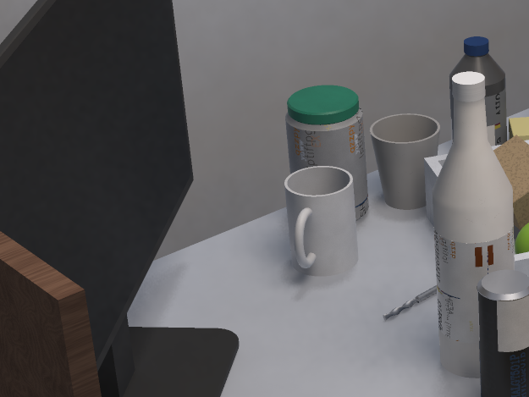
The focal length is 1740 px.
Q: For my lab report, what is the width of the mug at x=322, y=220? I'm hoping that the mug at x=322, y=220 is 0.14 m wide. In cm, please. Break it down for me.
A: Depth: about 186.4 cm
Opposite edges: (288, 224), (354, 218)
Apparent size = sqrt((354 - 288)^2 + (224 - 218)^2) = 66 px
Real size = depth * apparent size / focal length = 186.4 * 66 / 1740 = 7.1 cm
